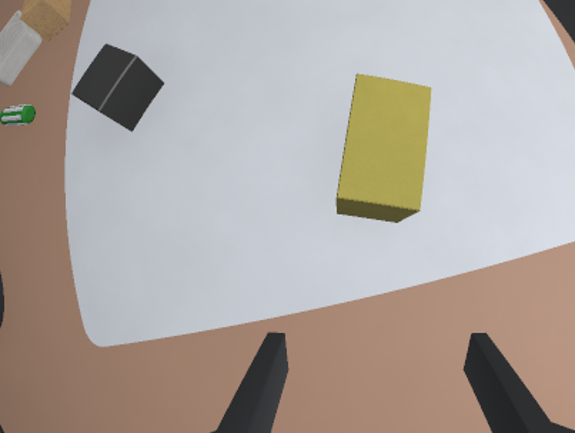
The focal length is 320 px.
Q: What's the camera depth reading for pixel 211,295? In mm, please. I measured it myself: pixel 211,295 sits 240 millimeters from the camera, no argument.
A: 240
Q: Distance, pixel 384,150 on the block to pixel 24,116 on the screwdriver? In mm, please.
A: 408
